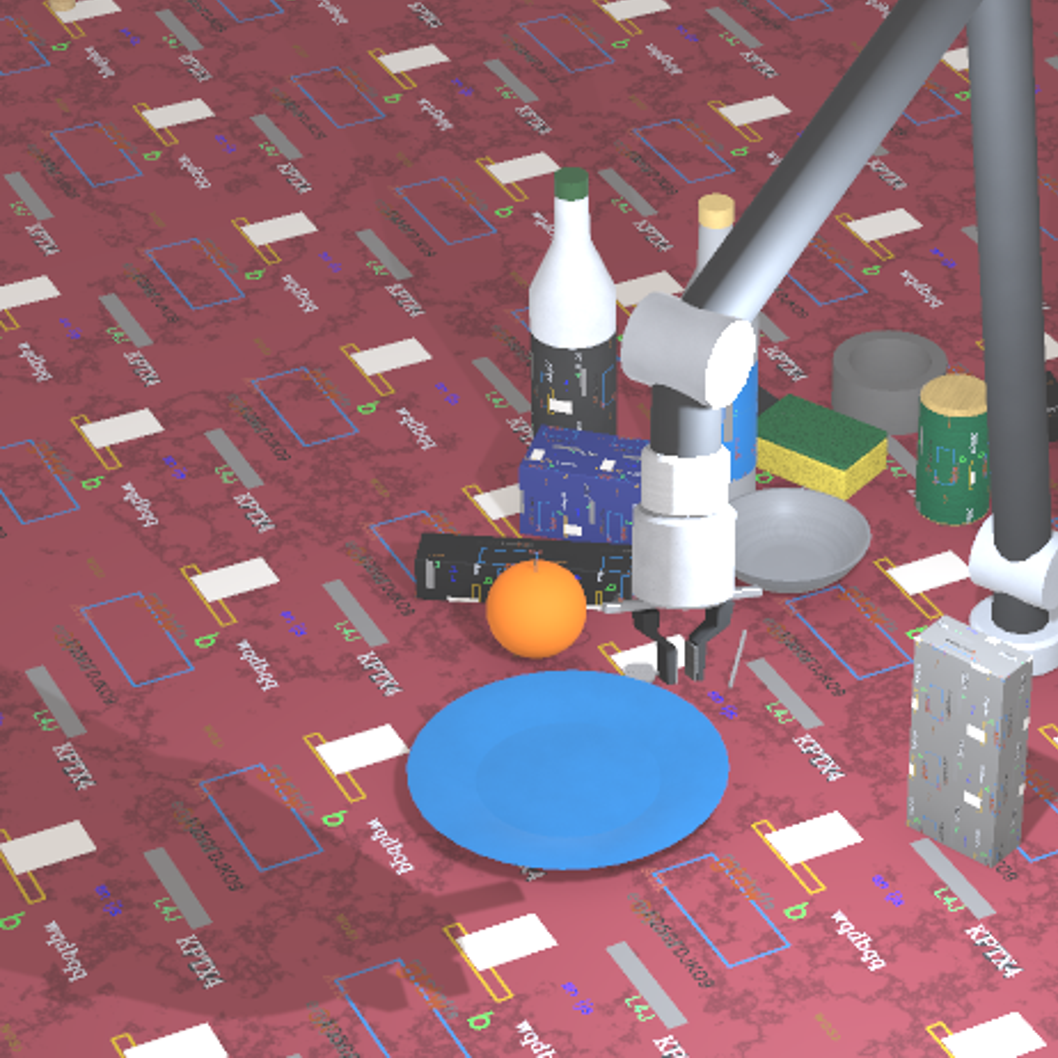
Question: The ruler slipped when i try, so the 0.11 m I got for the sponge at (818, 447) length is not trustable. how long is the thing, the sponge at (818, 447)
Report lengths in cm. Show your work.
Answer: Distance from the camera ≈ 343.0 cm
Edges: (758, 425), (878, 471)
Apparent size = √((878 − 758)² + (471 − 425)²) = 129 px
Focal length ≈ 3840 px
Physical size = distance from the camera × apparent size ÷ focal length = 343.0 × 129 ÷ 3840 = 11.5 cm
